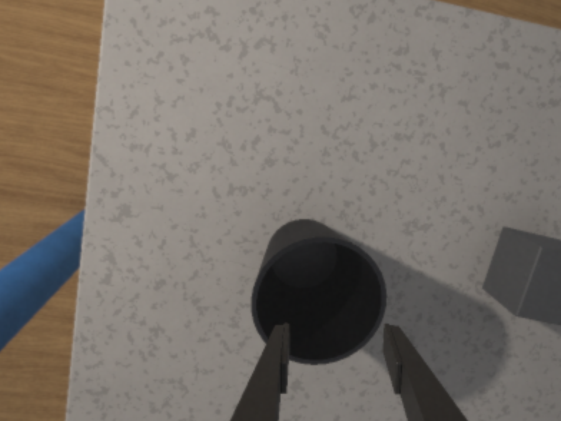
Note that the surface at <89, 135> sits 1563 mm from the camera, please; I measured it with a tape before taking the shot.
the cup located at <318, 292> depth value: 462 mm
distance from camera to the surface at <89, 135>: 1563 mm
